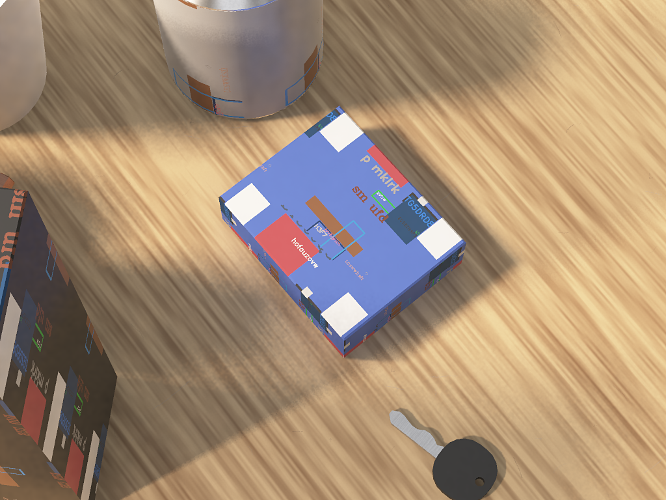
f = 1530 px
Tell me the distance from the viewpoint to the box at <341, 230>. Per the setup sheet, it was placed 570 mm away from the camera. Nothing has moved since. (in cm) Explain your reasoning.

Distance from the camera = 57.0 cm, as given
So the depth is 57.0 cm.
